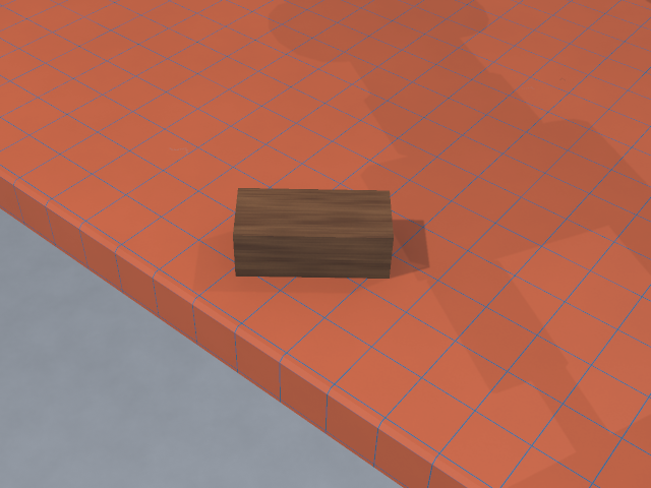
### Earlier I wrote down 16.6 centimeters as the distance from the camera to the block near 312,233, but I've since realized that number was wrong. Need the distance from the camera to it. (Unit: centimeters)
35.5 centimeters

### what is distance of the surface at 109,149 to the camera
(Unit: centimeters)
43 centimeters

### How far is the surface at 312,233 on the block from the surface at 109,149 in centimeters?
13.3 centimeters

